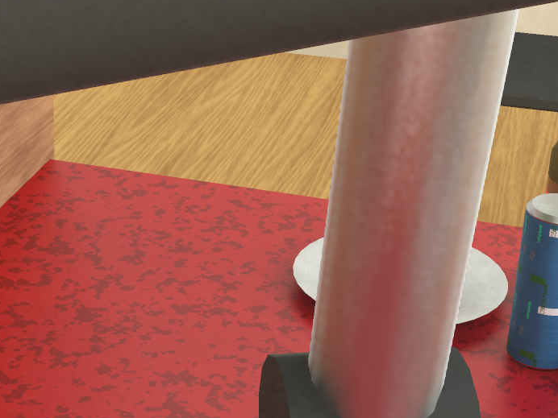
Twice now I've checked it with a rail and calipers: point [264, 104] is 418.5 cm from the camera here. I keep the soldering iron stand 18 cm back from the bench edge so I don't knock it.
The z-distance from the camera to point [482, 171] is 71.7 cm.
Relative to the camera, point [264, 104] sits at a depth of 418.5 cm.
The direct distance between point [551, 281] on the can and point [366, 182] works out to 46.5 cm.
